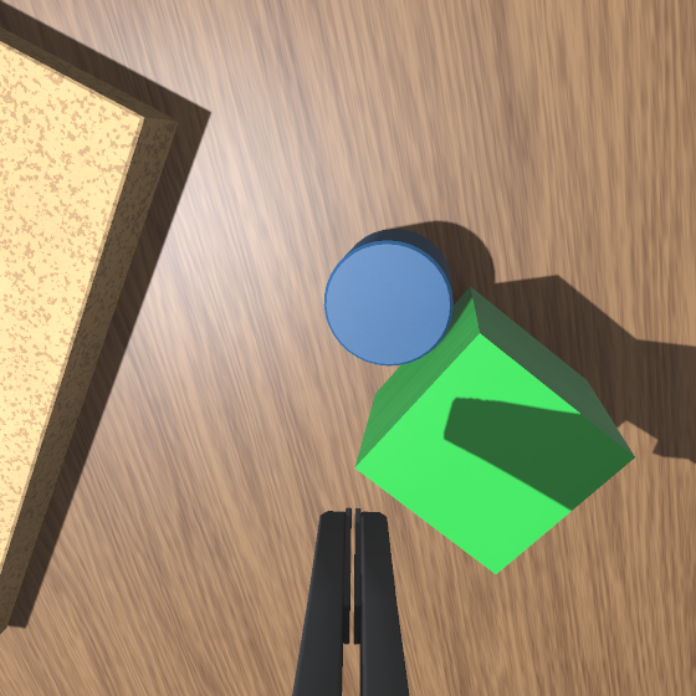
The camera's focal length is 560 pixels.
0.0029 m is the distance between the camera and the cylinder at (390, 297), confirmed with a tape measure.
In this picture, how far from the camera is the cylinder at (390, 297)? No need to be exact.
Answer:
It looks closer to 0.16 m, so I'd double-check that 0.0029 m.
